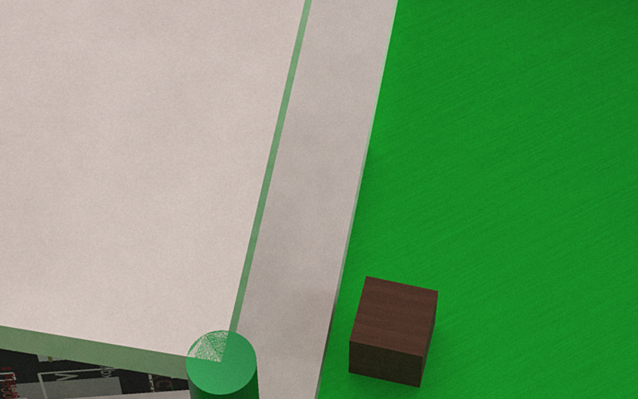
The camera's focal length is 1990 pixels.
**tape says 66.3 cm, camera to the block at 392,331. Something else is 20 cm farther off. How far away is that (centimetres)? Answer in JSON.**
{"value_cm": 86.3}

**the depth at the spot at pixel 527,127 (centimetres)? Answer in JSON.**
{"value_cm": 73.2}

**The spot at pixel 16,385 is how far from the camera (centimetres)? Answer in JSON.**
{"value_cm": 65.3}

